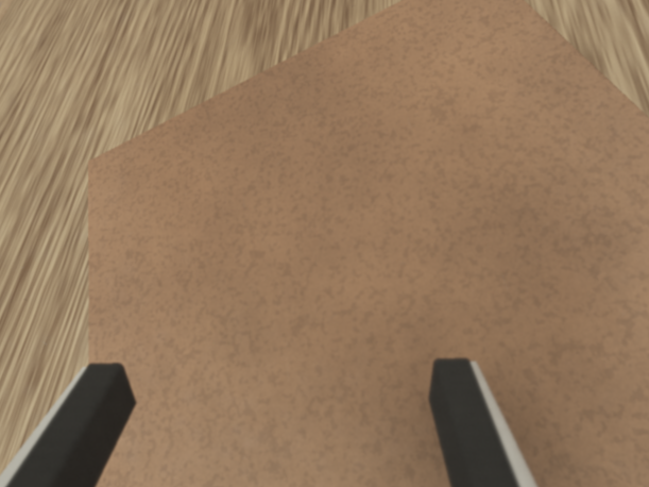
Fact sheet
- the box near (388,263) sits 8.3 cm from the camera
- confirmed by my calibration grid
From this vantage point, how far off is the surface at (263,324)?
8.6 cm
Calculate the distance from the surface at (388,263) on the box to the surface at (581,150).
4.3 cm
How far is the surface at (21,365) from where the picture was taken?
14.4 cm
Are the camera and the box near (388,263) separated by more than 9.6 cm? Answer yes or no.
no
